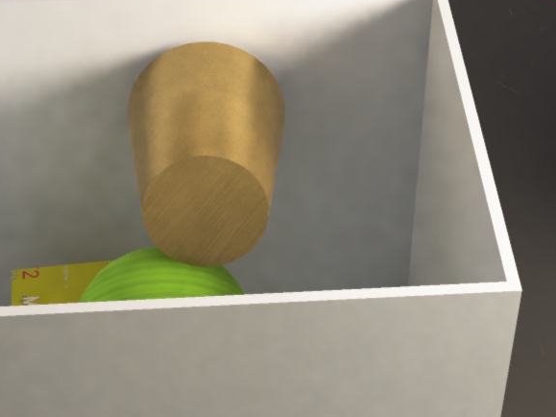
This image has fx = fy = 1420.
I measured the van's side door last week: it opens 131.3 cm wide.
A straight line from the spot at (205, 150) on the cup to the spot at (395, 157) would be 16.7 cm long.
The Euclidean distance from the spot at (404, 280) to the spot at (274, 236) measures 8.4 cm.
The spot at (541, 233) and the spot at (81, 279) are 29.3 cm apart.
